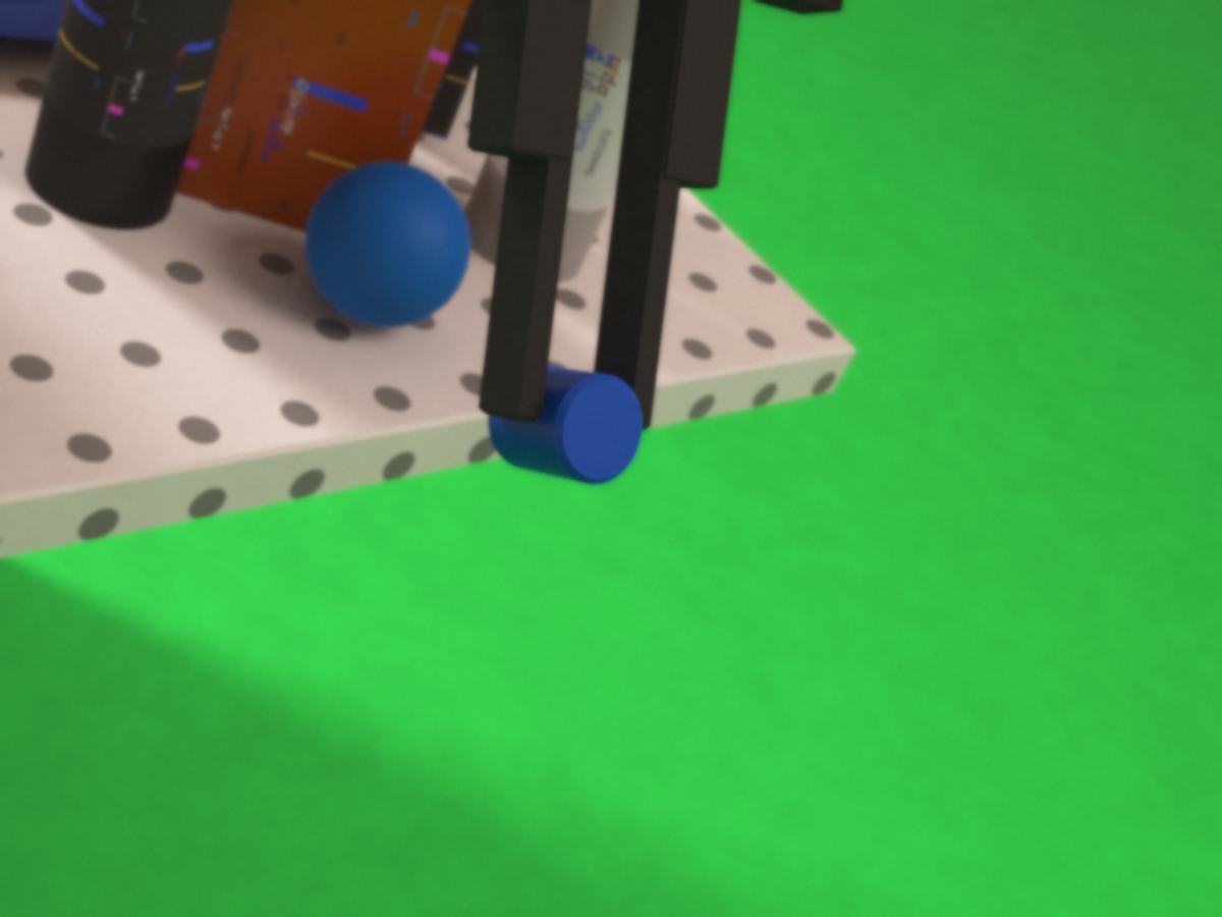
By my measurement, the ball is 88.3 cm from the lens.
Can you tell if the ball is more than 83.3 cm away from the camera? Yes.
